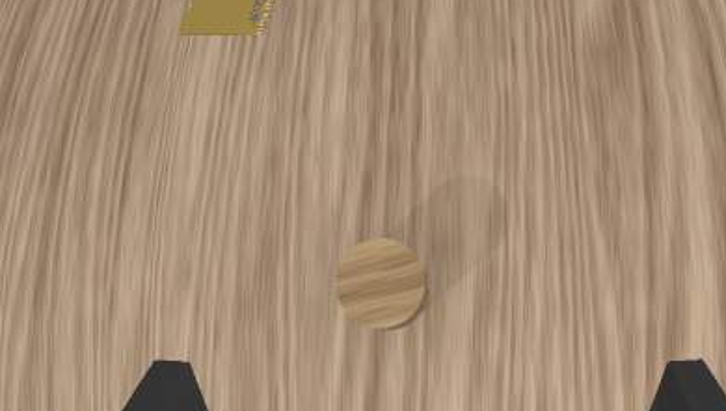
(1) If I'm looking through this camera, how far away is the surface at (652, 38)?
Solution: about 25 cm
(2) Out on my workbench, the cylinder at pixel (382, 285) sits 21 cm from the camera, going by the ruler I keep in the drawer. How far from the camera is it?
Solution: 21 cm
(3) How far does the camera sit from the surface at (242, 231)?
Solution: about 25 cm
